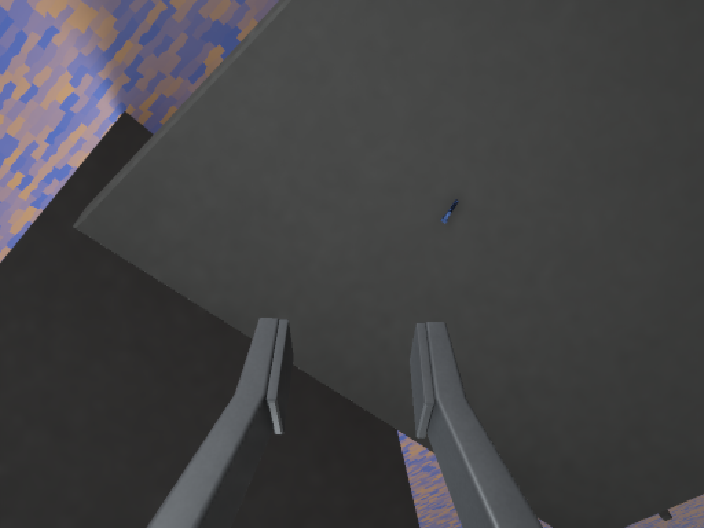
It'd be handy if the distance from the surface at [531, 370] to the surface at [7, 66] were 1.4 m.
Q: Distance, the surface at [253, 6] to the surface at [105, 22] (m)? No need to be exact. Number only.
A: 0.32
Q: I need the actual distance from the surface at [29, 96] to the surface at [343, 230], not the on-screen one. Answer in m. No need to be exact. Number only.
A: 1.08
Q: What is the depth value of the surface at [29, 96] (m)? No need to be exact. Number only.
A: 1.04
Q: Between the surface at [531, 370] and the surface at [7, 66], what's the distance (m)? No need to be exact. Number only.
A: 1.21
